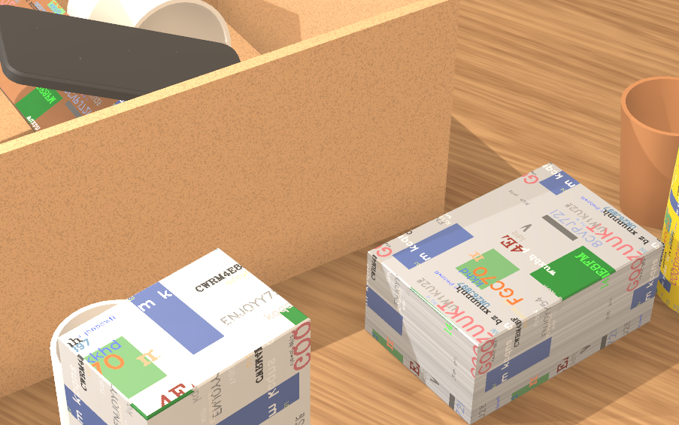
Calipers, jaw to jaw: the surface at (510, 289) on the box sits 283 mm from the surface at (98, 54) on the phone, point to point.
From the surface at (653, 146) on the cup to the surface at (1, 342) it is 422 mm.
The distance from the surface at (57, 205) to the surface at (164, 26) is 315 mm.
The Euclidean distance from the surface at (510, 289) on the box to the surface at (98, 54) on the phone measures 283 mm.
